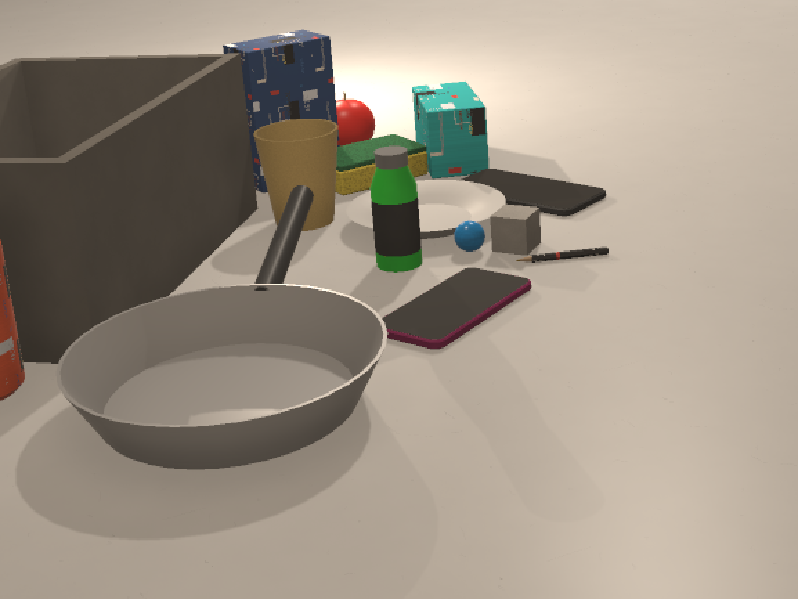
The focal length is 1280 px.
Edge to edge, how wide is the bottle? ~4.1 cm
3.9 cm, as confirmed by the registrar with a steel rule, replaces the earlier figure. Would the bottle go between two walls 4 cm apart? yep
